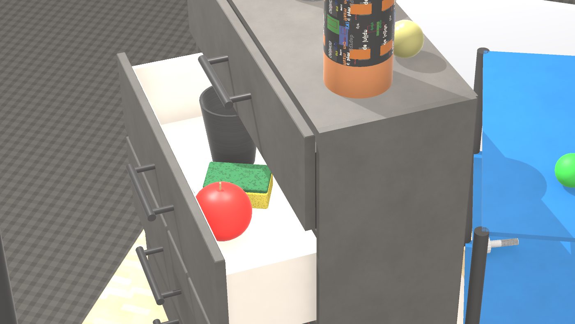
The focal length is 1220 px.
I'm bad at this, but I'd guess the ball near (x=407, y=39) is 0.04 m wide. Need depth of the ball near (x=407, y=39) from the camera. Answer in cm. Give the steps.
Physical size: about 3.3 cm
Opposite edges: (394, 38), (423, 39)
Size in the image = sqrt((423 - 394)^2 + (39 - 38)^2) = 29 px
Distance from the camera = focal length * physical size / size in the image = 1220 * 3.3 / 29 = 138.8 cm
